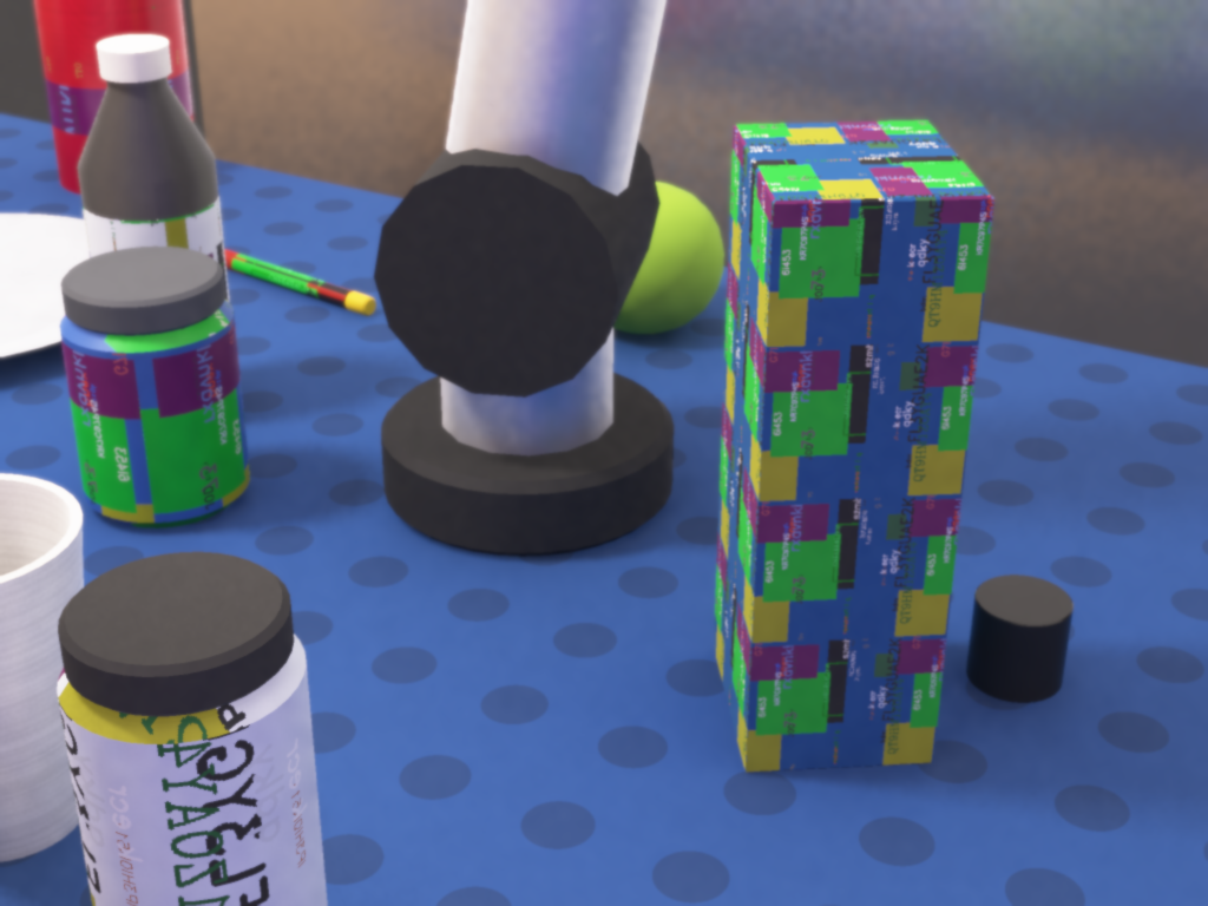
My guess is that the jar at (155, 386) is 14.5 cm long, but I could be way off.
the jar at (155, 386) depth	70.7 cm
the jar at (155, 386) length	11.7 cm
